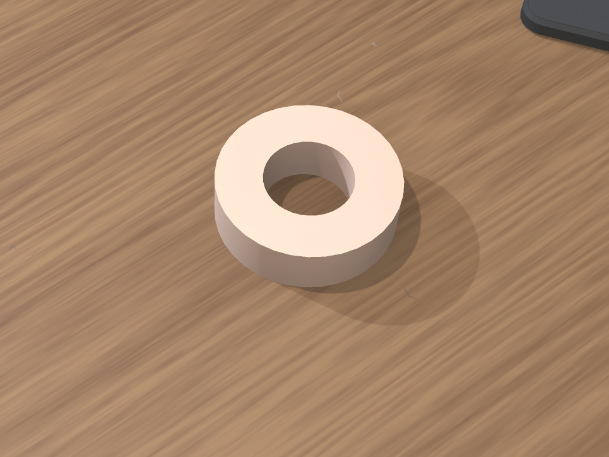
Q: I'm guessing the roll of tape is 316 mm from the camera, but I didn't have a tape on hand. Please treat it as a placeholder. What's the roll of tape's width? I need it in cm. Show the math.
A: Depth ~ 41.7 cm
Edge pixels: (214, 196), (402, 196)
Span in pixels = 402 - 214 = 188 px
Focal length ~ 1220 px
Physical span = depth * span in pixels / focal length = 41.7 * 188 / 1220 = 6.4 cm
